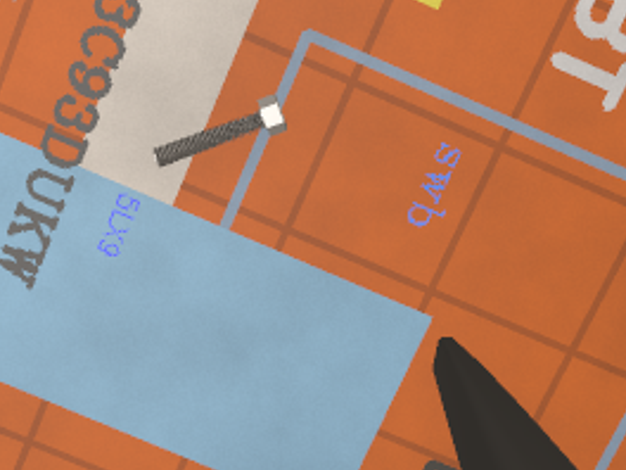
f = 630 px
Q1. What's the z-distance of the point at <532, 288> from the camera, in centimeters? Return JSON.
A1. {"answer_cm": 19.3}

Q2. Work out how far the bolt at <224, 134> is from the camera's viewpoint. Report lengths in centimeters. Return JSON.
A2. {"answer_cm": 17.1}

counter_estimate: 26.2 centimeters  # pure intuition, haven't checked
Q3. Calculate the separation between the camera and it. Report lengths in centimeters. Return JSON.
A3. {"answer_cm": 17.1}

